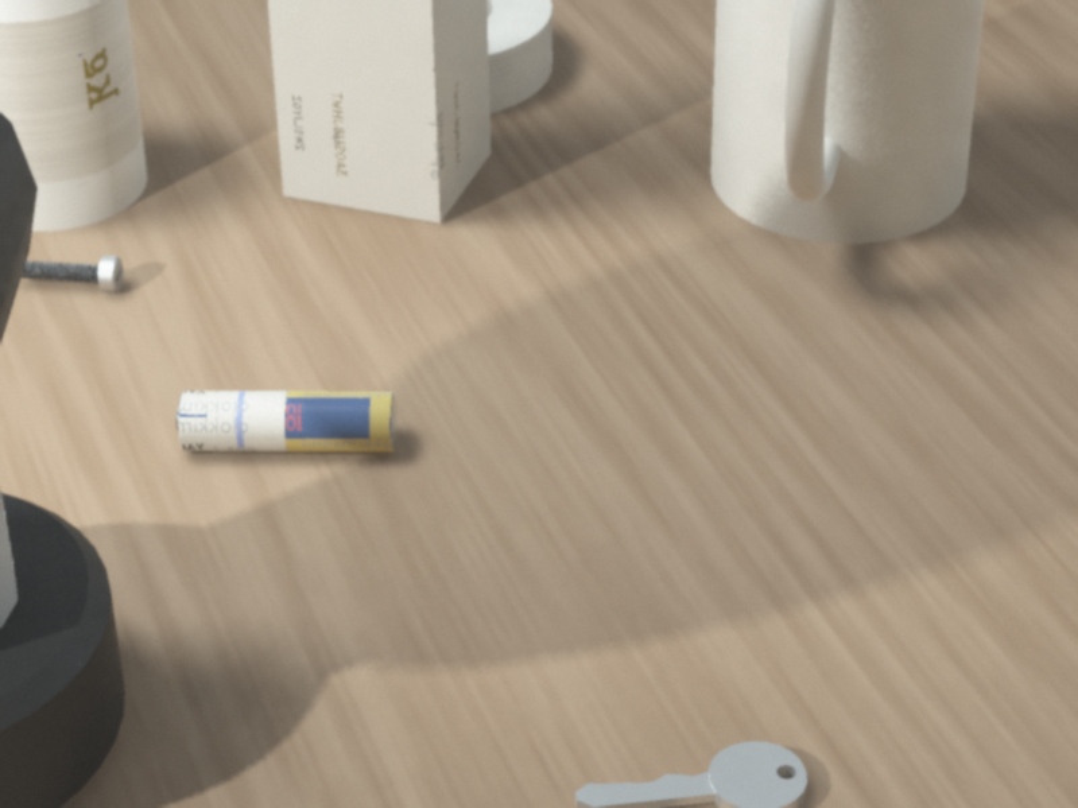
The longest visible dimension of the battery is 51 millimetres.
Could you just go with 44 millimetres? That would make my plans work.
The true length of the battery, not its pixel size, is 51 millimetres.
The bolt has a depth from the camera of 654 millimetres.
